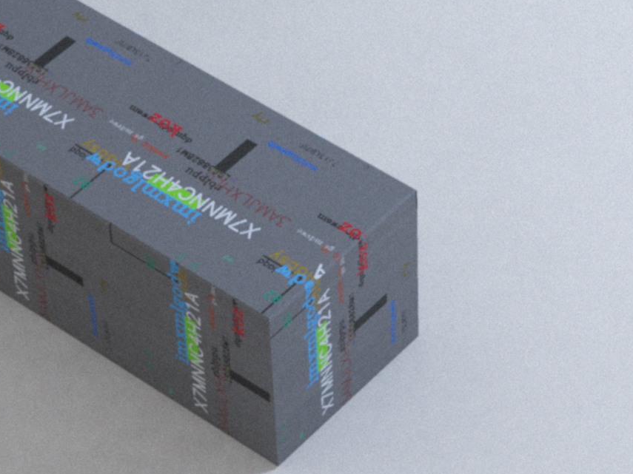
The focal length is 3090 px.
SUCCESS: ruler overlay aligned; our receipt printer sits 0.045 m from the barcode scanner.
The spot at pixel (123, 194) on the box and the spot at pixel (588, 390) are 0.17 m apart.
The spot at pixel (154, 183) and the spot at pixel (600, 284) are 0.166 m apart.
